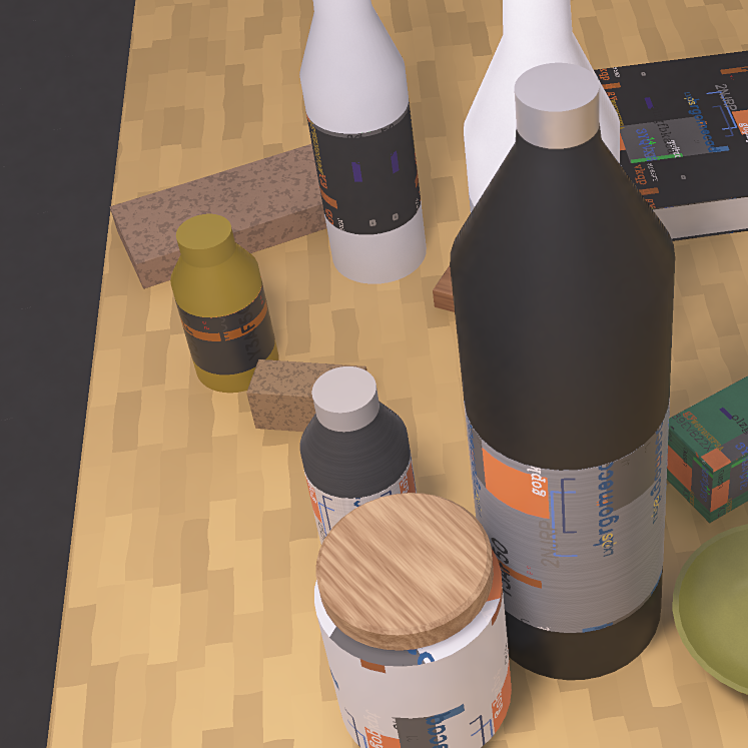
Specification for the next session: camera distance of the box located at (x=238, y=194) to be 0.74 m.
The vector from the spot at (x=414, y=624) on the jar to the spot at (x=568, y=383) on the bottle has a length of 0.12 m.
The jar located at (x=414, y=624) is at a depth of 0.6 m.
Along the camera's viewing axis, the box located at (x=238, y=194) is 0.94 m out.
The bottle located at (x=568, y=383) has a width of 0.08 m.
